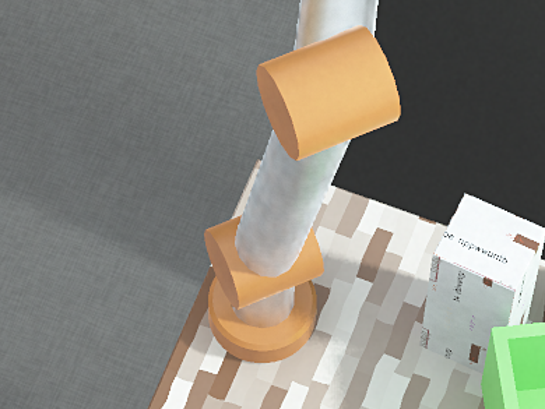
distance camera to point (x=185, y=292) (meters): 3.8
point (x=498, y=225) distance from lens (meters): 2.6
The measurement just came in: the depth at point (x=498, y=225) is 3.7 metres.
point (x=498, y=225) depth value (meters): 3.7
